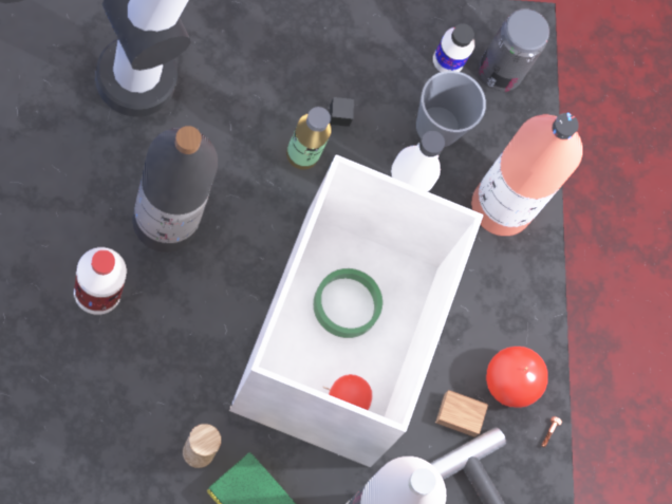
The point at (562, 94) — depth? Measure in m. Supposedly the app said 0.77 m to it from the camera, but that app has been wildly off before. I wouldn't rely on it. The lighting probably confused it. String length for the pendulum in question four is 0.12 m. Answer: 3.53
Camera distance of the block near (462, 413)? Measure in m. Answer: 2.48
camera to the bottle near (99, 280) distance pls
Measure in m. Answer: 2.35
